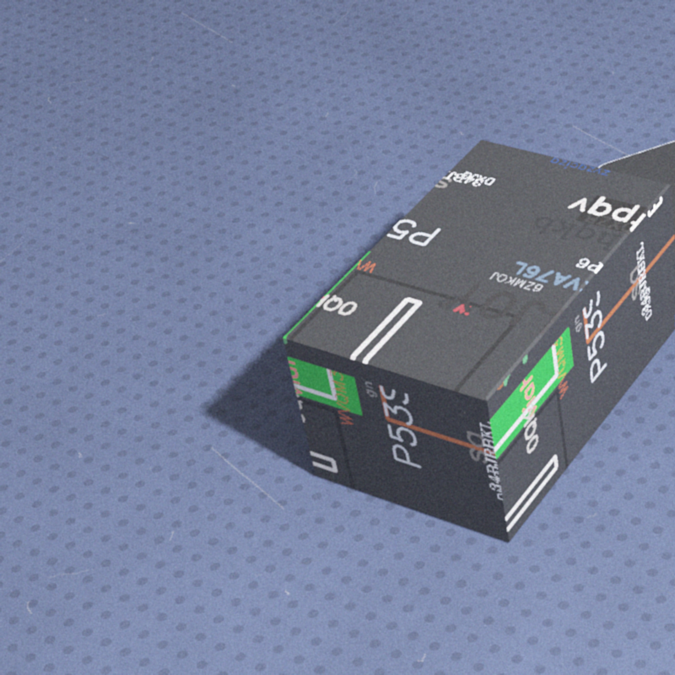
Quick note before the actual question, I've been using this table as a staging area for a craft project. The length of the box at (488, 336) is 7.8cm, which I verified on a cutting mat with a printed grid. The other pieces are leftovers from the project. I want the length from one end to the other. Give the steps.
Real span ≈ 7.8 cm (as stated)
There's nothing to calculate: the length is 7.8 cm.
